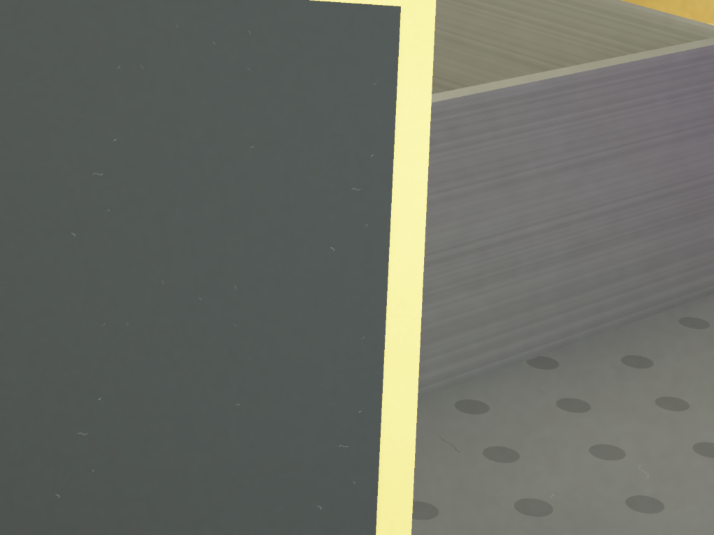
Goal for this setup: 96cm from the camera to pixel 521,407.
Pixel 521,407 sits 75.2cm from the camera.
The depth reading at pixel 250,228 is 49.4cm.
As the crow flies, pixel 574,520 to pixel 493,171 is 14.5cm.
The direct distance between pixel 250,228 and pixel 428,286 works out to 24.7cm.
